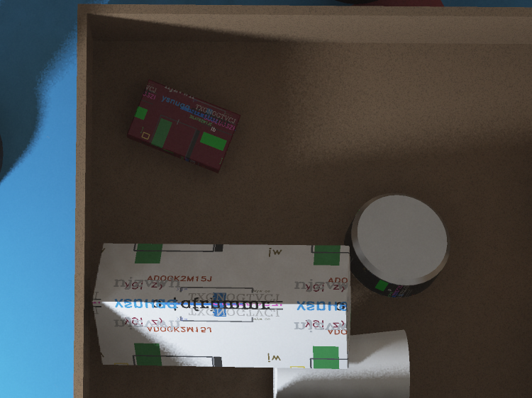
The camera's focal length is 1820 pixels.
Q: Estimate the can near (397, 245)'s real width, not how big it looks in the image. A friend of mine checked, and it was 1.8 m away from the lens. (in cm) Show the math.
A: Depth = 180.0 cm (from the question)
Opposite edges: (354, 217), (438, 273)
Apparent span = sqrt((438 - 354)**2 + (273 - 217)**2) = 101 px
Physical span = depth * apparent span / focal length = 180.0 * 101 / 1820 = 10.0 cm
